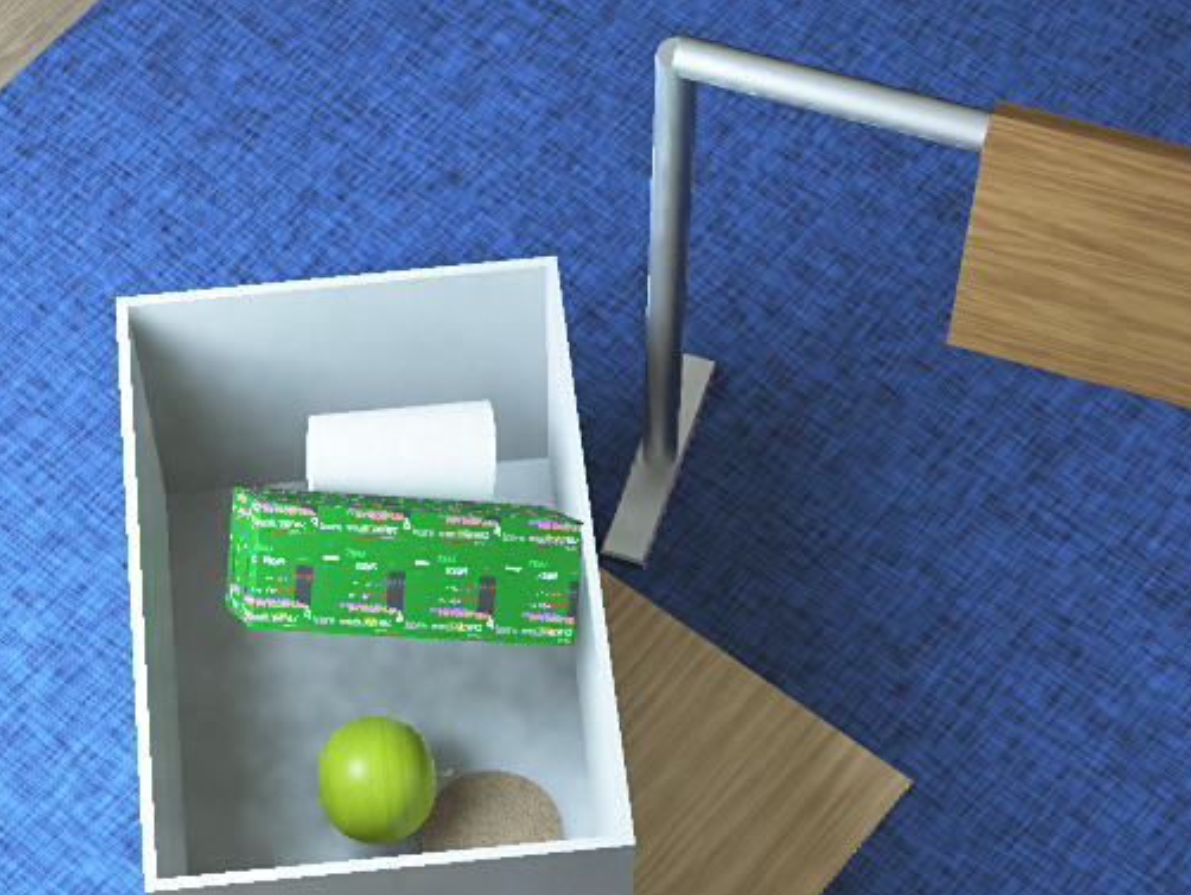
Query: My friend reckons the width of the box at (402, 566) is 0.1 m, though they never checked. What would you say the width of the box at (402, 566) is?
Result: 0.08 m
